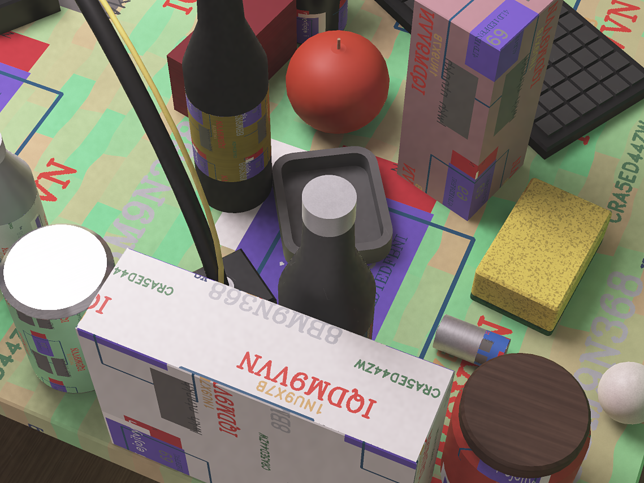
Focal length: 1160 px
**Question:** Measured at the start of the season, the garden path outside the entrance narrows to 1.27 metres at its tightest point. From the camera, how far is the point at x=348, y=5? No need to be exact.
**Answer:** About 1.04 metres.

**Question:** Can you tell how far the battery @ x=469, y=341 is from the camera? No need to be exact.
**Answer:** About 0.82 metres.

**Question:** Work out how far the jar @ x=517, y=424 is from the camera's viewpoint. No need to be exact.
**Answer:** About 0.7 metres.

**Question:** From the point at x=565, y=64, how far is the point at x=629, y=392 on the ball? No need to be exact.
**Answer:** About 0.32 metres.

